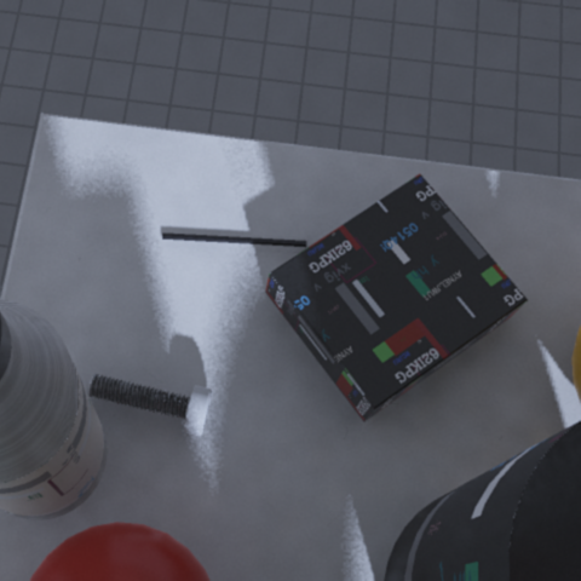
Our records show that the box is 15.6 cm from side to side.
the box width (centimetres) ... 15.6
